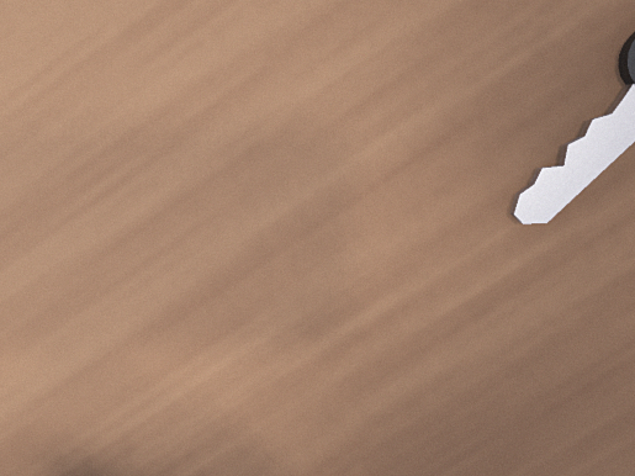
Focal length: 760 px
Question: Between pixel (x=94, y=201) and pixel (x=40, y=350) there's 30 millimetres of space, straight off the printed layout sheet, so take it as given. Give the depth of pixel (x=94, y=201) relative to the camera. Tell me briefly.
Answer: 135 millimetres from the camera.

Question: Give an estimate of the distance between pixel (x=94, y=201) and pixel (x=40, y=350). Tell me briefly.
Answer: 30 millimetres

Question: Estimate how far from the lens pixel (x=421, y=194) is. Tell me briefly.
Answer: 136 millimetres.

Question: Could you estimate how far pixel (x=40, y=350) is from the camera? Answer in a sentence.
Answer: That's 138 millimetres.

